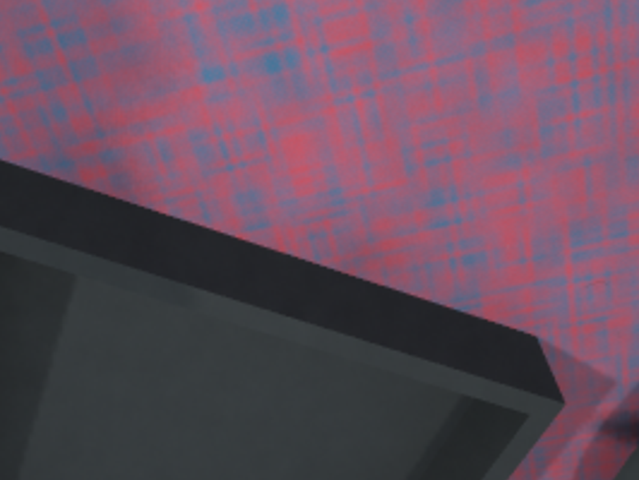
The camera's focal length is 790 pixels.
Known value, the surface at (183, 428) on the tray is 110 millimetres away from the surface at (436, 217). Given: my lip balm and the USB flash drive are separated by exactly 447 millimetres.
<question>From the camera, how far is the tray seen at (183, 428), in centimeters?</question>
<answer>Depth: 26 centimetres.</answer>
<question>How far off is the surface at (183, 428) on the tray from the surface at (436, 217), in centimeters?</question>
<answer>The stated value is 11 centimetres.</answer>
